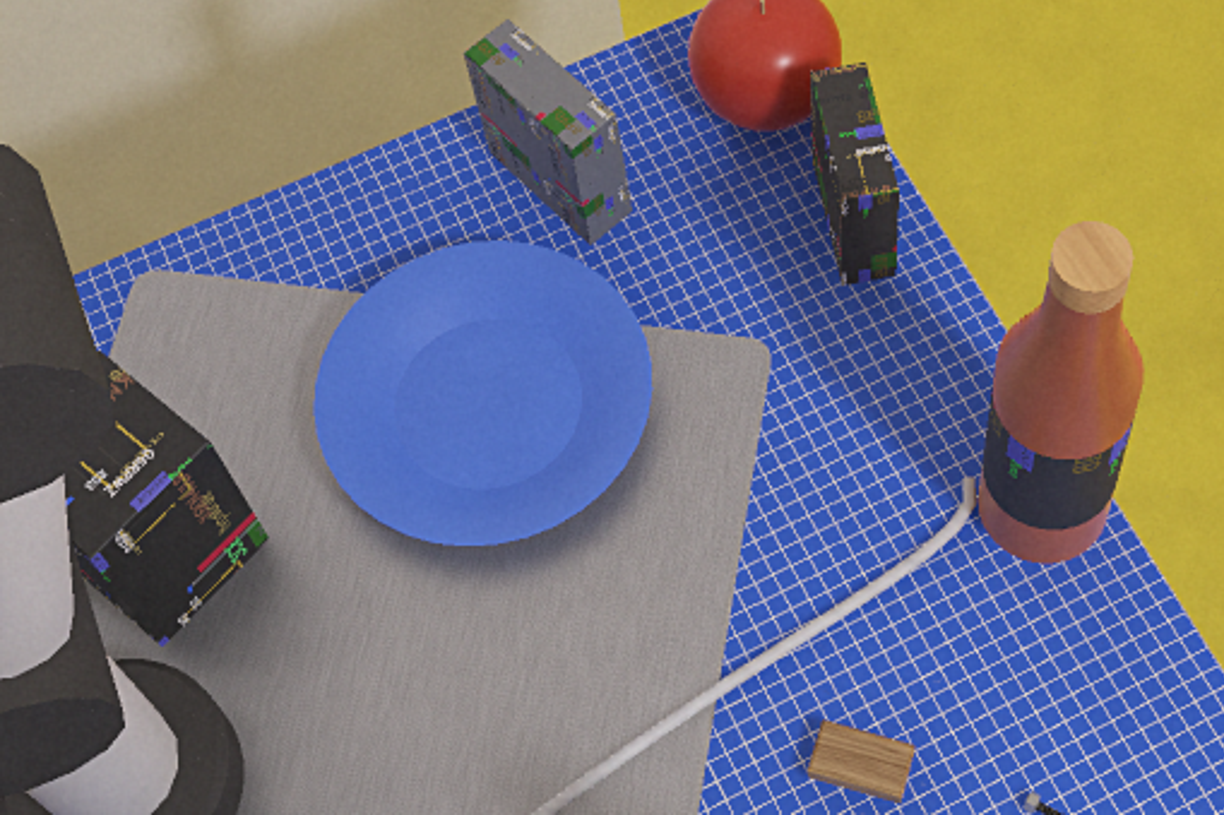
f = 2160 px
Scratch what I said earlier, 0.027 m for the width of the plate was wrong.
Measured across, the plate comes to 0.157 m.
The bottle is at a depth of 0.851 m.
